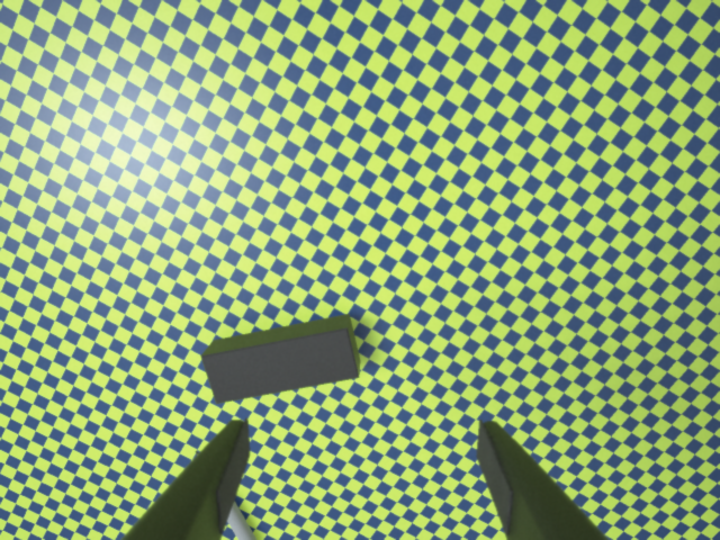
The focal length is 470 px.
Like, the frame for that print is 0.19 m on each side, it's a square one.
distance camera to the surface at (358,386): 0.28 m.
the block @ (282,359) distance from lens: 0.251 m.
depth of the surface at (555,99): 0.236 m.
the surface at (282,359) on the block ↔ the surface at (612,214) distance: 0.193 m.
